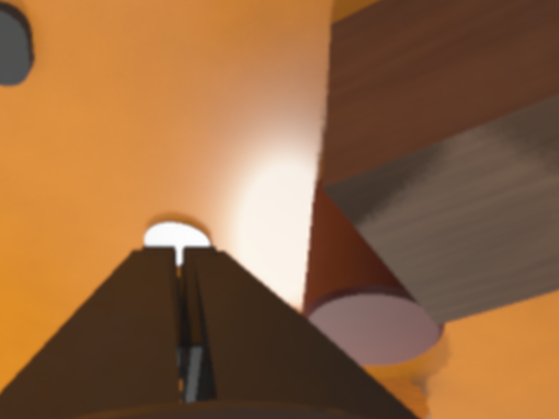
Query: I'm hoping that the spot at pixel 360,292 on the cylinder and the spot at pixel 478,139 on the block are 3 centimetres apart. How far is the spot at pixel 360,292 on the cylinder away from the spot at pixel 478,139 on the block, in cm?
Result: 5 cm
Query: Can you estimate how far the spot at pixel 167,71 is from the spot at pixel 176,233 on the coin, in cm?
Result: 5.4 cm
